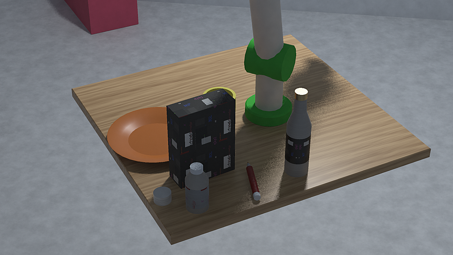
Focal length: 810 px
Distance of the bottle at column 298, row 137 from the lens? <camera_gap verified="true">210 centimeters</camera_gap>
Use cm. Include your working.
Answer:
Depth = 210.0 cm (as stated)
So the depth is 210.0 cm.
